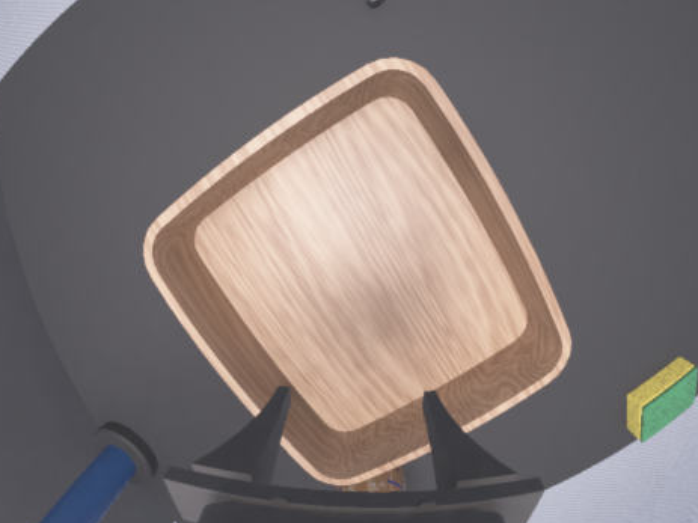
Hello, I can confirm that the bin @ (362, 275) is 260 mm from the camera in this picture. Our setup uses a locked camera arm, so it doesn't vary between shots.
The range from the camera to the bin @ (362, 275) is 260 mm.
